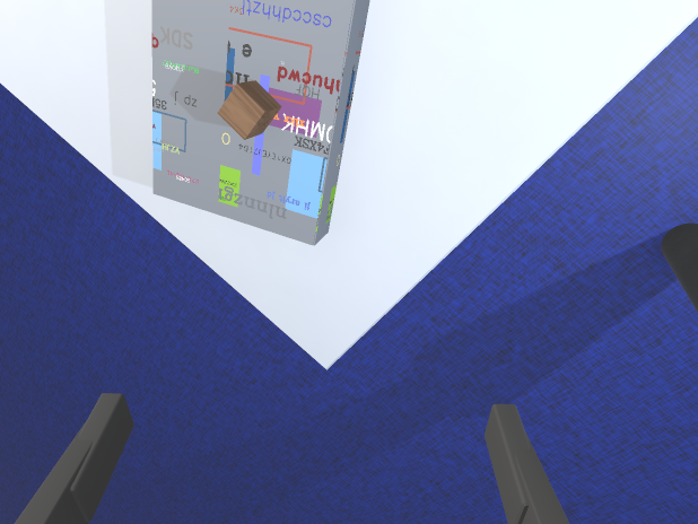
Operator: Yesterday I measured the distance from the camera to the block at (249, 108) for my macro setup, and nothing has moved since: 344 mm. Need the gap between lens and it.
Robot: Based on your figure, 344 mm.
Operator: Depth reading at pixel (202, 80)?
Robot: 377 mm.
